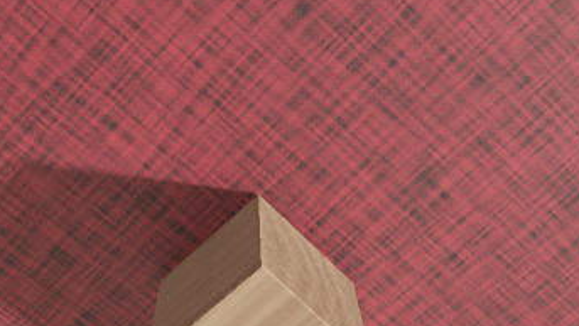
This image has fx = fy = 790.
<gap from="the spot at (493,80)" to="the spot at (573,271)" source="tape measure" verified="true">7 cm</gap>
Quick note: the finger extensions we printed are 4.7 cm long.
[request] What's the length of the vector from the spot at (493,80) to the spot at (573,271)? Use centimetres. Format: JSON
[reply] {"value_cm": 7}
